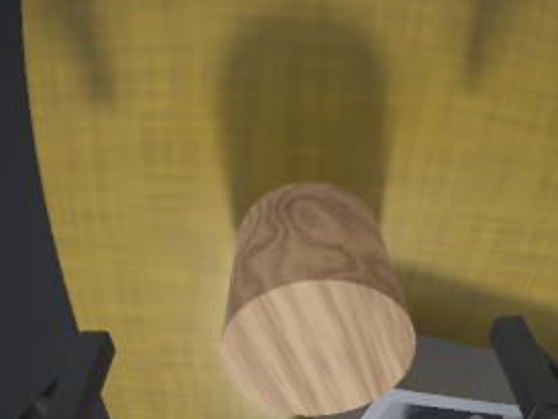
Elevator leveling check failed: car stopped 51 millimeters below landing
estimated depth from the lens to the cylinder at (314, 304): 103 millimeters
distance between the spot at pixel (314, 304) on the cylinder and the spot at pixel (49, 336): 1516 millimeters
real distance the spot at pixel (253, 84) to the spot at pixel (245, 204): 42 millimeters
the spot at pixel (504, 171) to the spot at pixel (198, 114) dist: 107 millimeters
